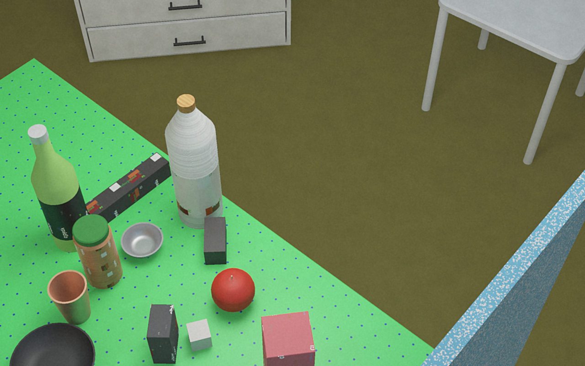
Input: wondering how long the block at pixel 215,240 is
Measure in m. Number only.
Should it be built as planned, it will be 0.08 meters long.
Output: 0.09
